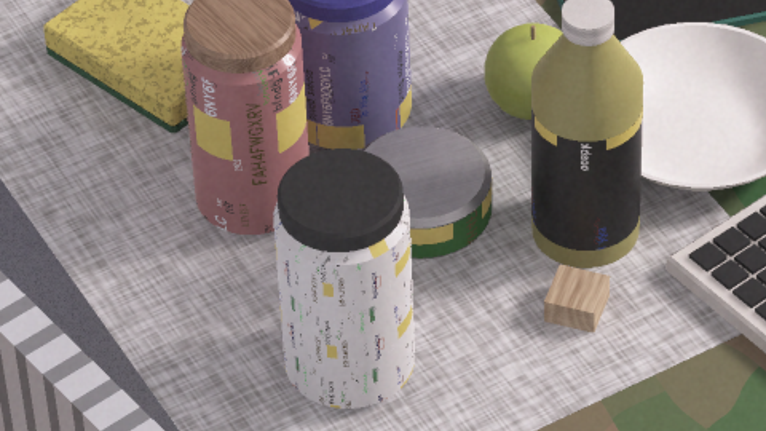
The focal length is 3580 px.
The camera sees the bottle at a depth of 2.06 meters.
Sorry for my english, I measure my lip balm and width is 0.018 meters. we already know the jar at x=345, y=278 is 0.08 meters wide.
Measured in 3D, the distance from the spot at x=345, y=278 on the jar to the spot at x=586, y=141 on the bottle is 0.19 meters.
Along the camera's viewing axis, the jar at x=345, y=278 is 2.11 meters out.
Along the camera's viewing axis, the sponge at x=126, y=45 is 2.39 meters out.
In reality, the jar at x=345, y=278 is 0.08 meters wide.
